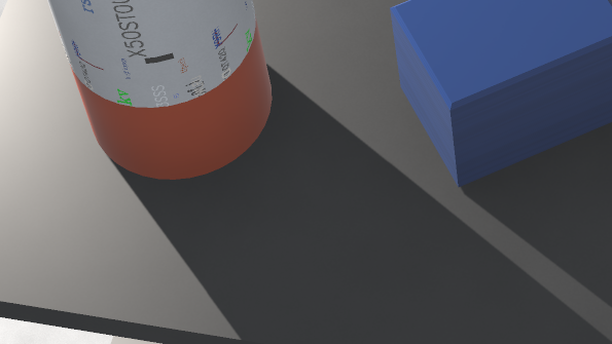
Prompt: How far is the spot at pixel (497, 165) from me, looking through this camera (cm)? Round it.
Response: 68 centimetres

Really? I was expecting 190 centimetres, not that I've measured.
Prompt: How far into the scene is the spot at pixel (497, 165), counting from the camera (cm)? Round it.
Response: 68 centimetres

